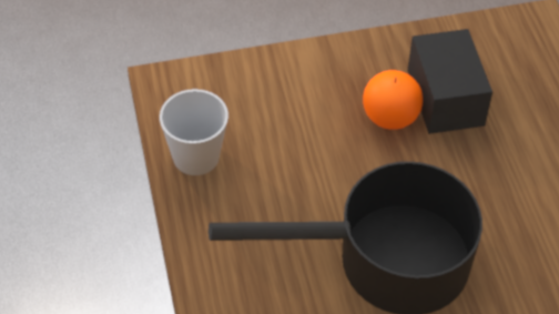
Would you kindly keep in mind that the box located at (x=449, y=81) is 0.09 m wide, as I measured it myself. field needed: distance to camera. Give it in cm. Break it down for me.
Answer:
Real size ≈ 9.0 cm (your figure)
Opposite edges: (421, 90), (484, 69)
Apparent size = √((484 − 421)² + (90 − 69)²) = 66 px
Focal length ≈ 1250 px
Depth = focal length × real size / apparent size = 1250 × 9.0 / 66 = 170.5 cm
